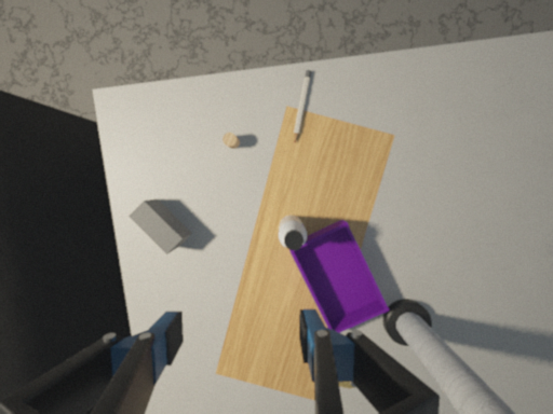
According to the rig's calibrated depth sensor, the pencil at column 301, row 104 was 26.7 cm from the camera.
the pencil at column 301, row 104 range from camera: 26.7 cm.
